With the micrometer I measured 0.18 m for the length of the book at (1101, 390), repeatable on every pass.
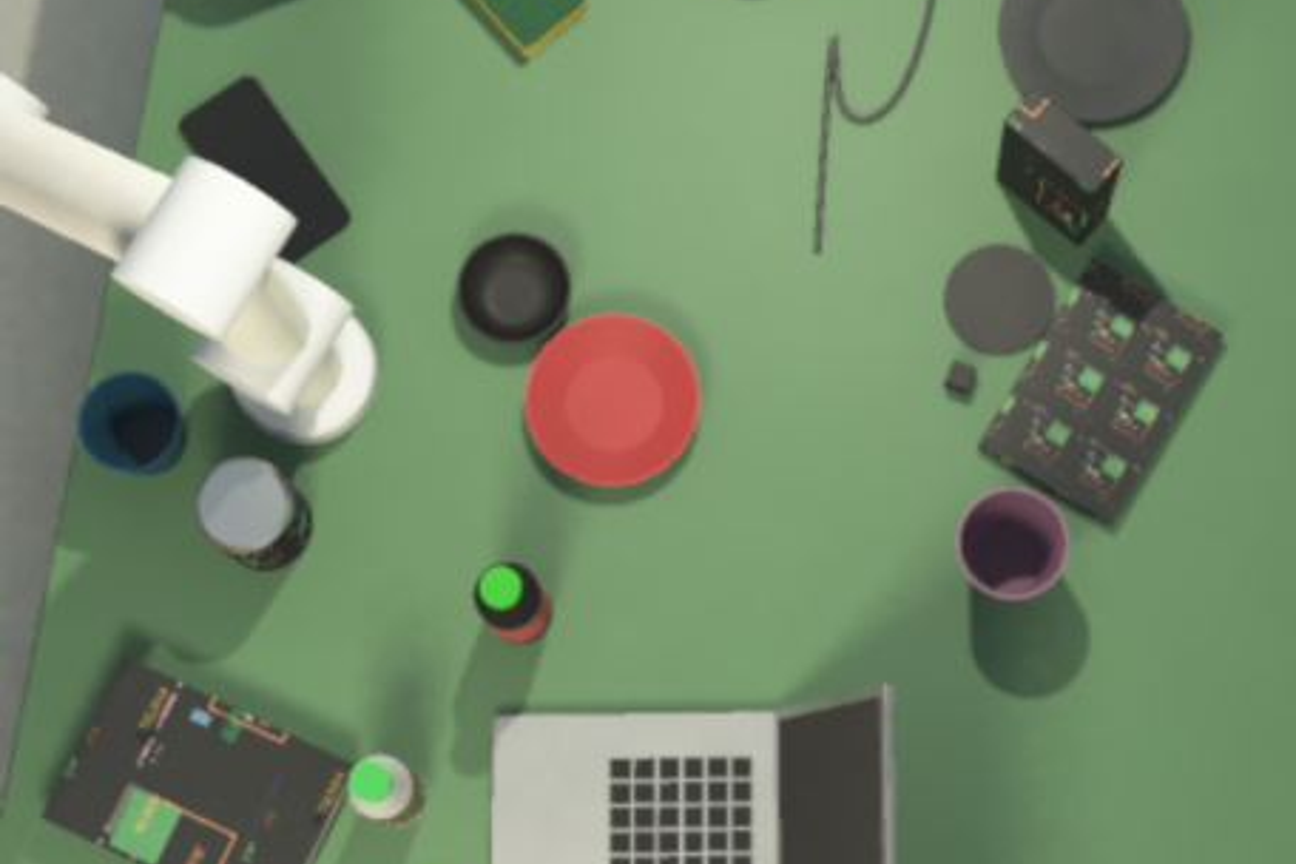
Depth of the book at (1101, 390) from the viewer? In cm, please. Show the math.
Physical size ≈ 18.0 cm, as given
Endpoints: (1043, 486), (1157, 296)
Apparent size = sqrt((1157 - 1043)^2 + (486 - 296)^2) = 222 px
Focal length ≈ 3280 px
Distance = focal length * physical size / apparent size = 3280 * 18.0 / 222 = 265.9 cm
